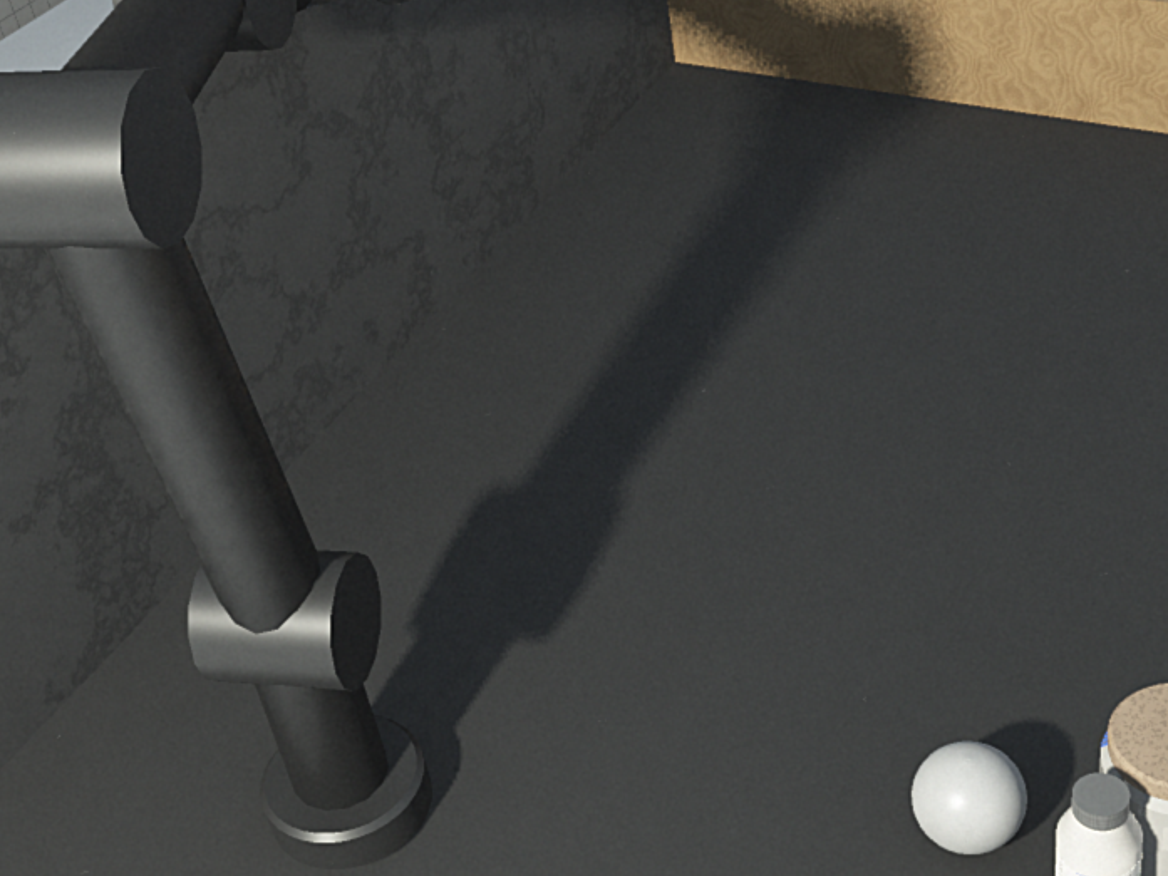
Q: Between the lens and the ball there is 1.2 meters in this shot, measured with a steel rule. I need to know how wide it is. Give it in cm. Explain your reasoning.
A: Depth ≈ 120.0 cm (your figure)
Edges: (912, 798), (1026, 798)
Apparent span = 1026 - 912 = 114 px
Focal length ≈ 1970 px
True span = depth · apparent span / focal length = 120.0 · 114 / 1970 = 6.9 cm
